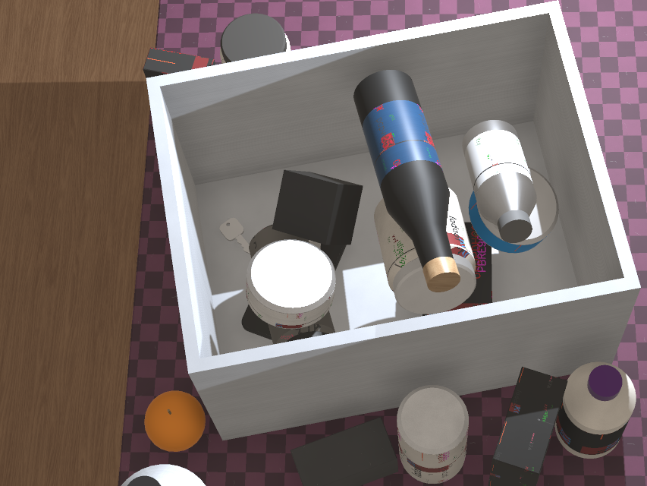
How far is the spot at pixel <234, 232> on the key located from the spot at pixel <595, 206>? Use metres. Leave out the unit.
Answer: 0.4
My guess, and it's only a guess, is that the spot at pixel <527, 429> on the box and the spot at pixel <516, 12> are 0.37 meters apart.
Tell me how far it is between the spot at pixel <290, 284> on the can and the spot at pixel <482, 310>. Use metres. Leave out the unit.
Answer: 0.2
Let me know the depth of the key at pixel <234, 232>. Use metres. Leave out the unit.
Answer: 1.49
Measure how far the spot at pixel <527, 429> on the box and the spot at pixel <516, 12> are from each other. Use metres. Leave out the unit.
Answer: 0.4
